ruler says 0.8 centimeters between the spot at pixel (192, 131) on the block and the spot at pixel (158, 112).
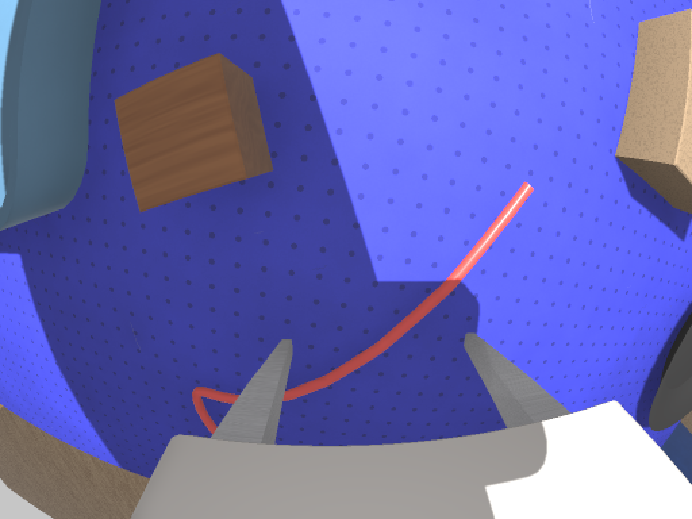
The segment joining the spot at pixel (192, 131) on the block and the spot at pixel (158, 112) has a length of 0.8 centimeters.
